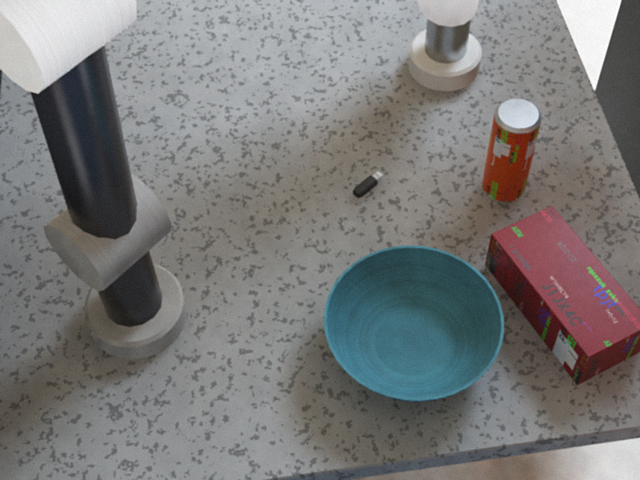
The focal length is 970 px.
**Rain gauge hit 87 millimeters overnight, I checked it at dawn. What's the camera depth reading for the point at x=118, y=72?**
About 1337 millimeters.

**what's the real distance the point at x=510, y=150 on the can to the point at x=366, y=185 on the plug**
186 millimeters

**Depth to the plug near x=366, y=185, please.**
Maybe 1195 millimeters.

